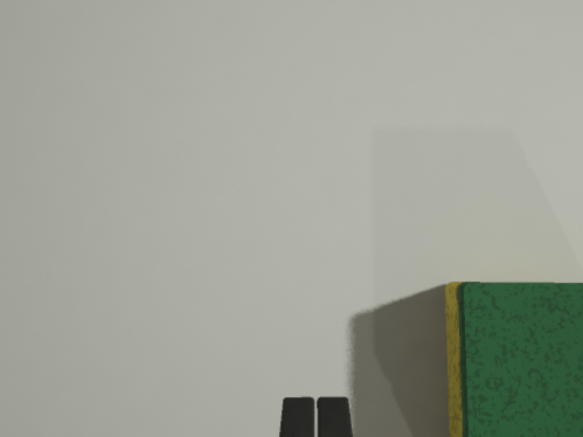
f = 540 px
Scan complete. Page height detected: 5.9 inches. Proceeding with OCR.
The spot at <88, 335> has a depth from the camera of 9.3 inches.
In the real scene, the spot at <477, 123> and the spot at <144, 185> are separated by 6 inches, point to point.
